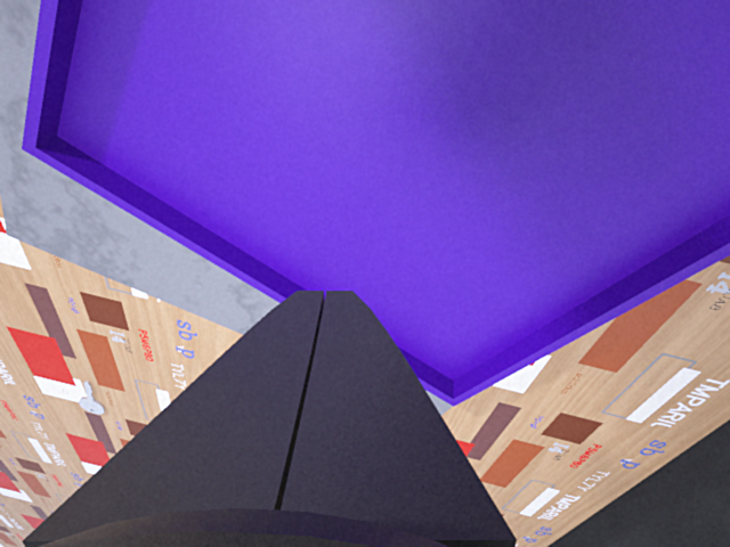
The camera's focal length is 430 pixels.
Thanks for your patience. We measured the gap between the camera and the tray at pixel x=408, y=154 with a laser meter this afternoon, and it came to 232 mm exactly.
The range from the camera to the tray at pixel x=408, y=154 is 232 mm.
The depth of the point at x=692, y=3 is 172 mm.
